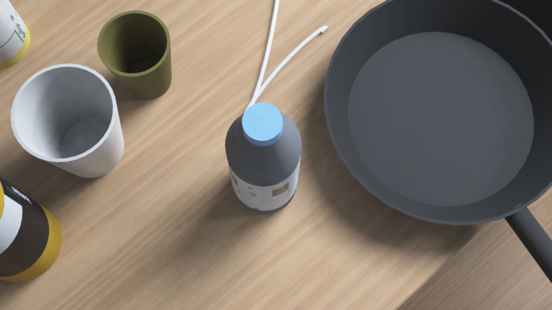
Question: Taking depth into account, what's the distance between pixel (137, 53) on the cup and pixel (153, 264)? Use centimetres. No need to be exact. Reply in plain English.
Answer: Around 21 centimeters, point to point.

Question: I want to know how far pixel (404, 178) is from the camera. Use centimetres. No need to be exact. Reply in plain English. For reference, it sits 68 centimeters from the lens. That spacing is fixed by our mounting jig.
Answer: The camera is 68 centimeters from pixel (404, 178).

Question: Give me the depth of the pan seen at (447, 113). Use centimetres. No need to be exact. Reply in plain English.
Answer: The camera is 70 centimeters from the pan seen at (447, 113).

